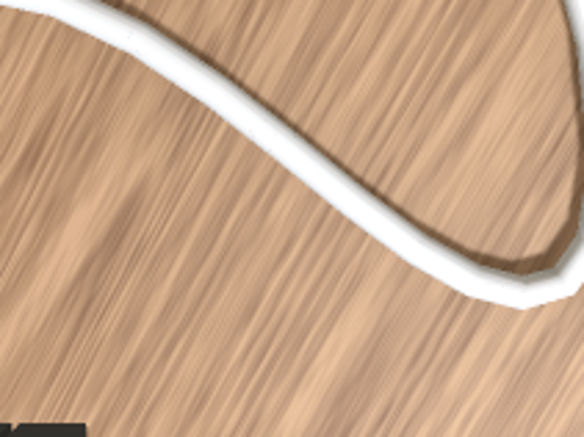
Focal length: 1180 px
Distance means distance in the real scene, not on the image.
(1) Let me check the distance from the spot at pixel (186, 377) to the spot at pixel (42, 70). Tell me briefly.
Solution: It's about 7cm.
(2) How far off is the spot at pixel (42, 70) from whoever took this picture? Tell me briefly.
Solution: I'd say 23.4cm.
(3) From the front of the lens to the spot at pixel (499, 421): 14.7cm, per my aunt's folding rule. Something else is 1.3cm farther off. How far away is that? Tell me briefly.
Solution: It works out to 16cm.
